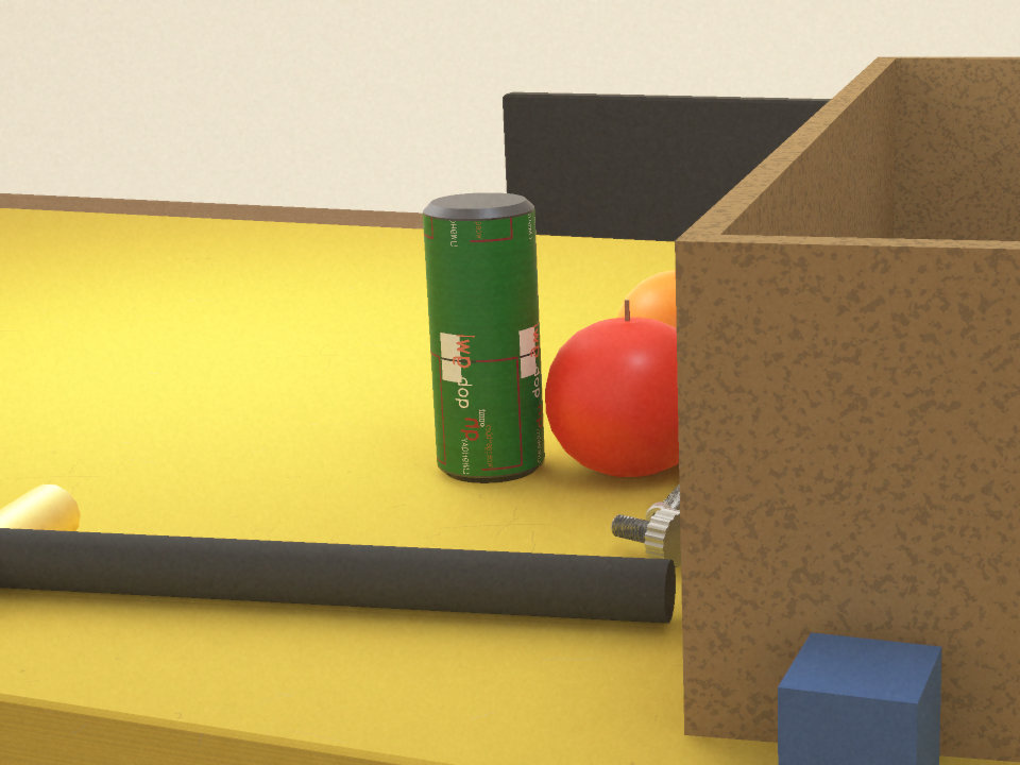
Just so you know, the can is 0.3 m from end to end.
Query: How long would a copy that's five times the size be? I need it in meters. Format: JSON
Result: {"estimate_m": 1.5}
